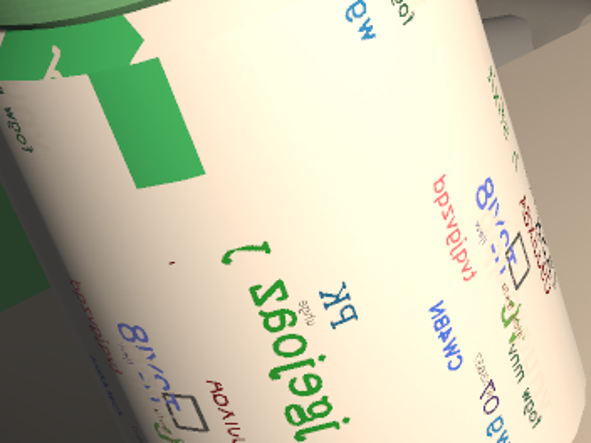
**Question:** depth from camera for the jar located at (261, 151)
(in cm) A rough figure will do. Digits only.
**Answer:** 22

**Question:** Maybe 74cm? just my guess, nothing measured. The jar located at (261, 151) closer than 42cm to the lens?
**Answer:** yes

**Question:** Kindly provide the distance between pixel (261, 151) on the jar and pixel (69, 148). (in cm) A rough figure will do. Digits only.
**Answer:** 3

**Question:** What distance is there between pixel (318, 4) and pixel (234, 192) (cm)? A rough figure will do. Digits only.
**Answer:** 3

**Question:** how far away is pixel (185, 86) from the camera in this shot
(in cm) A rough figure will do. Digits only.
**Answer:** 21

